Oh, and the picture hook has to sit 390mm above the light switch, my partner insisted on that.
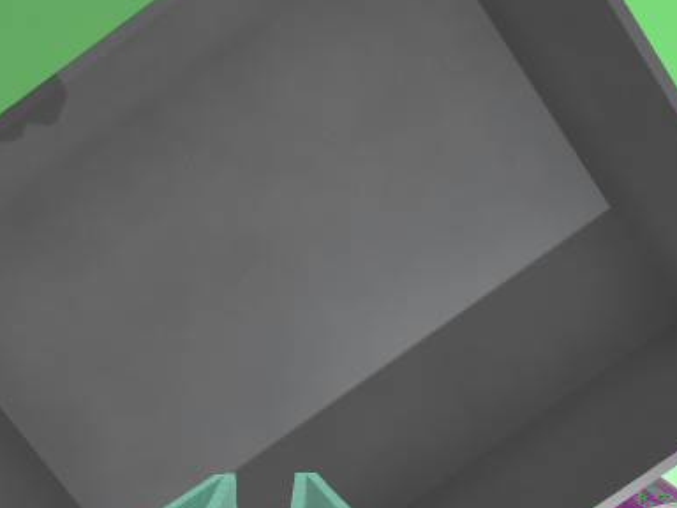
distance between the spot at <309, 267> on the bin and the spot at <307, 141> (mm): 60
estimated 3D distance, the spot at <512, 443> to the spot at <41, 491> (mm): 227
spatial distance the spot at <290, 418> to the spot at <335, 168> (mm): 125
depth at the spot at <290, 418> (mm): 307
